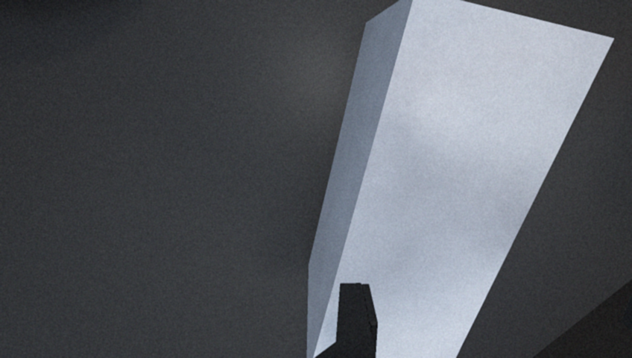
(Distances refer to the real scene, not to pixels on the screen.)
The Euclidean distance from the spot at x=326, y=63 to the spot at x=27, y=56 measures 14.5 cm.
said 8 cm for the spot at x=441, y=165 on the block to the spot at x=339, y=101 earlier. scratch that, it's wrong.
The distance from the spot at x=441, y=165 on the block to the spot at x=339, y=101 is 8.1 cm.
